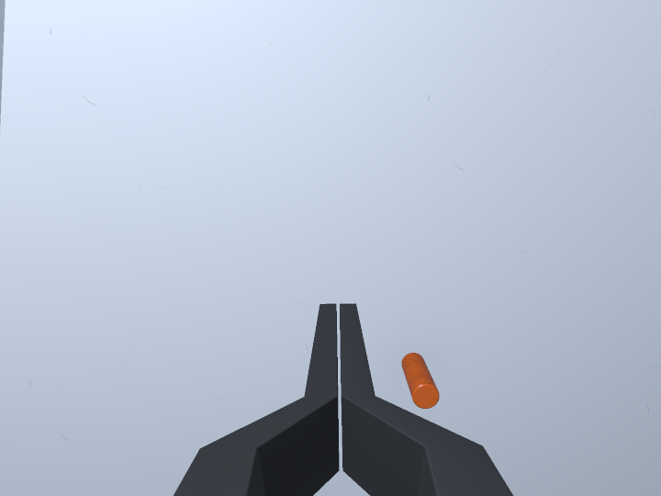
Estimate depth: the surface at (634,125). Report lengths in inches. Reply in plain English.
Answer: I'd say 10.3 inches.
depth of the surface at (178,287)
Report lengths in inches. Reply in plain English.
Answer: Around 11.4 inches.
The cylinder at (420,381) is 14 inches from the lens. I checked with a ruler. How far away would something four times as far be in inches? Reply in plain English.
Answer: Going by the figure you gave, it's 56 inches.
